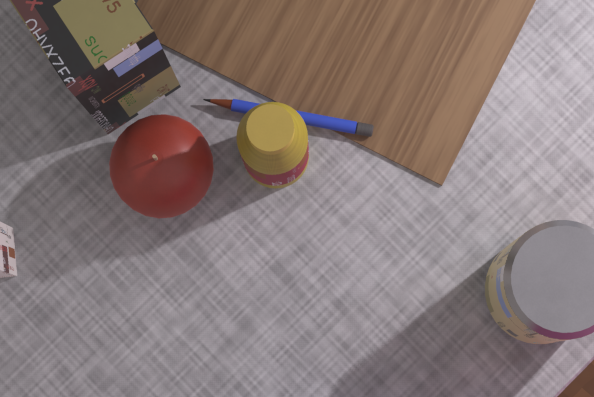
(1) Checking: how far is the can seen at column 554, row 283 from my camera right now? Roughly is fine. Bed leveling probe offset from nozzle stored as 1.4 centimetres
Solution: The can seen at column 554, row 283 sits 86 centimetres from the camera.
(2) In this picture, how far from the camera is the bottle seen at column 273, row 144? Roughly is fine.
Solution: The distance between the lens and the bottle seen at column 273, row 144 is 87 centimetres.
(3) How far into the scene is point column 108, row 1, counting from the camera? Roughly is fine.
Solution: The camera sees point column 108, row 1 at a depth of 83 centimetres.
